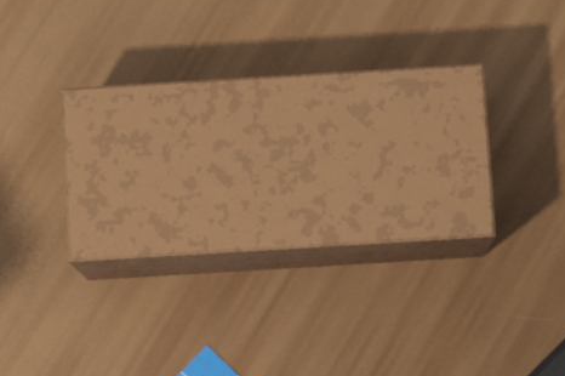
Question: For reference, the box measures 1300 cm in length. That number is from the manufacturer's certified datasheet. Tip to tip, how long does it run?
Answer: 1300 cm can't be right. It looks like about 11.1 cm.

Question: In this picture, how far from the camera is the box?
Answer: 56.8 cm.

